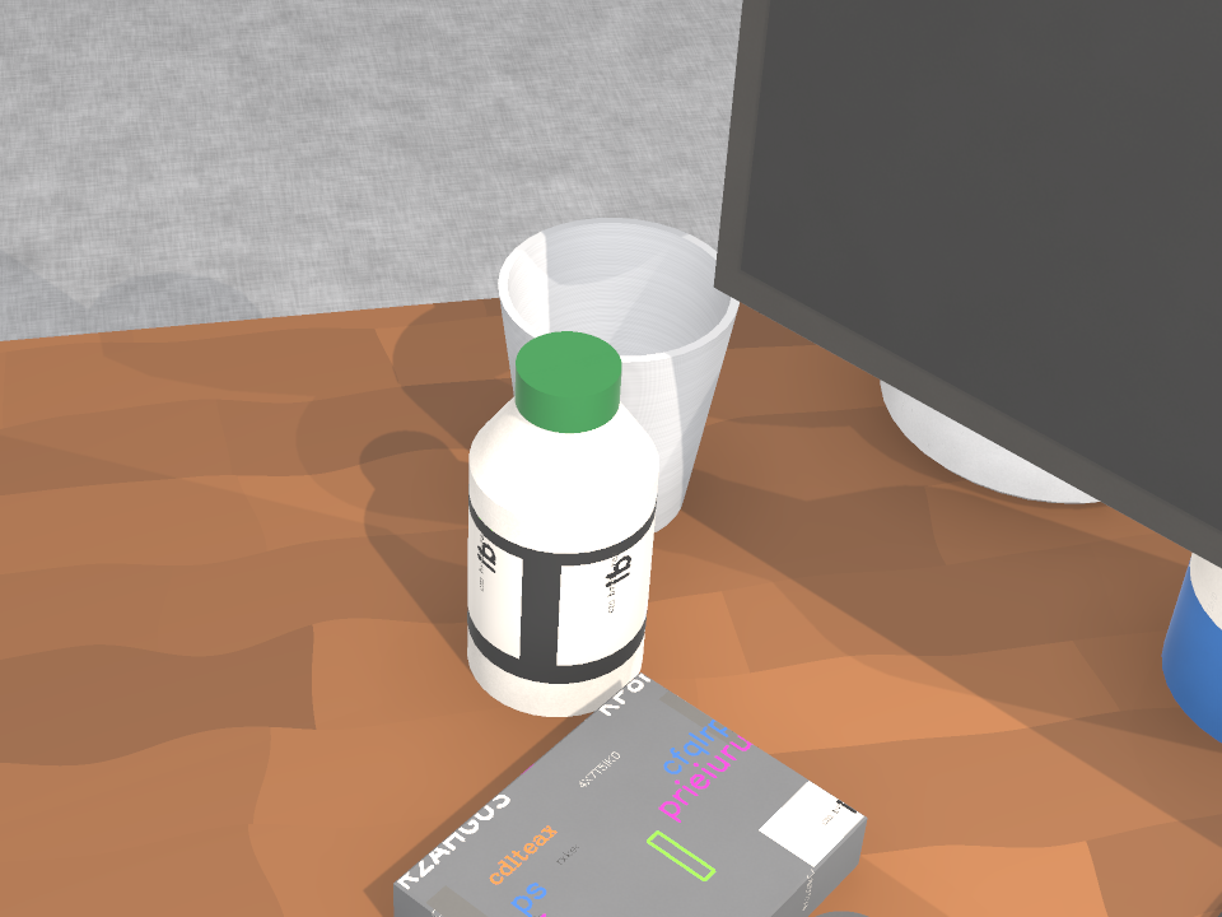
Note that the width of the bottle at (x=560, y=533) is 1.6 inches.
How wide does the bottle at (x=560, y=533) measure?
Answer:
1.6 inches
